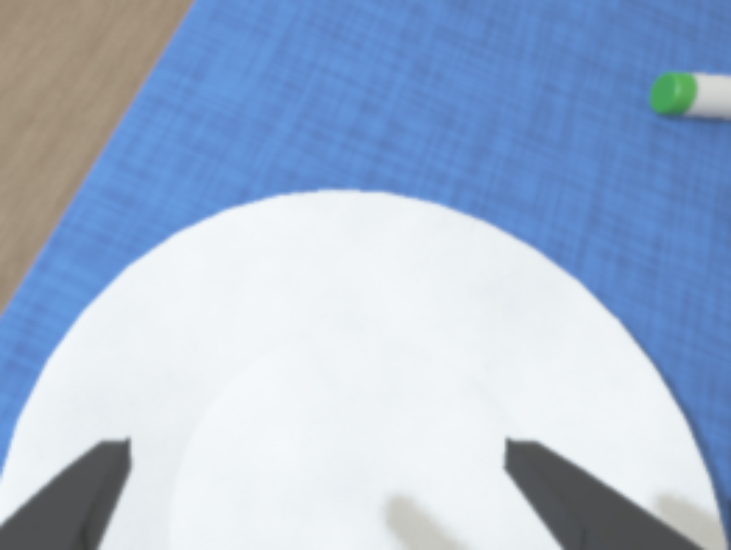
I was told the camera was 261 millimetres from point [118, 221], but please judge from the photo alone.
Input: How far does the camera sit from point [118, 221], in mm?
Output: 225
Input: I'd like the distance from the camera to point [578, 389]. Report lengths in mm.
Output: 239
